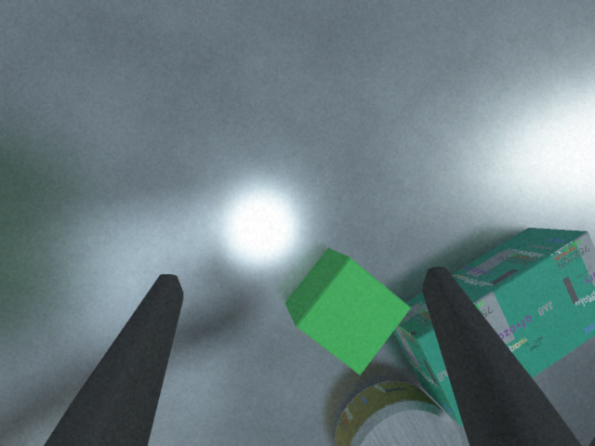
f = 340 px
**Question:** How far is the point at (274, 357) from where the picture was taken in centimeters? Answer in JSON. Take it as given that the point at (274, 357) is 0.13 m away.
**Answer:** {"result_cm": 13}

